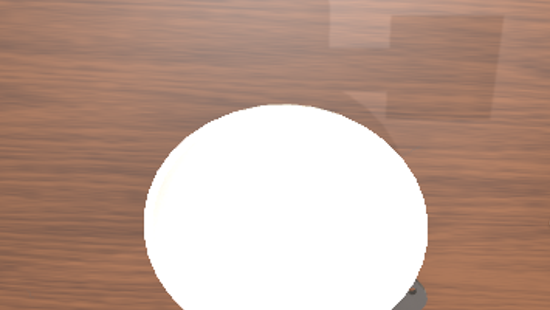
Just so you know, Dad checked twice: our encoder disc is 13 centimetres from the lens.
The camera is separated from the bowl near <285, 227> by 27.6 centimetres.
